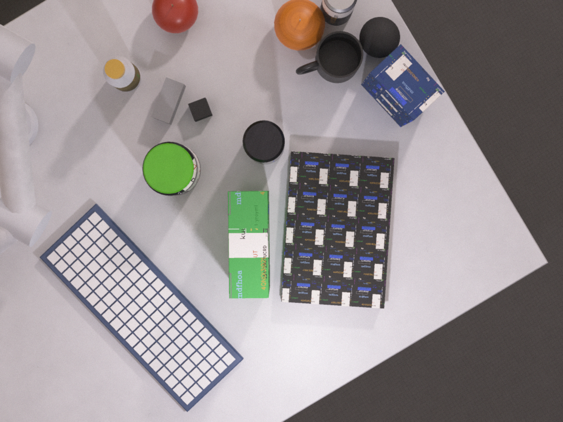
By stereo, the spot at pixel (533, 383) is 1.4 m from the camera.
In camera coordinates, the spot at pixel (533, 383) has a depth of 1.4 m.
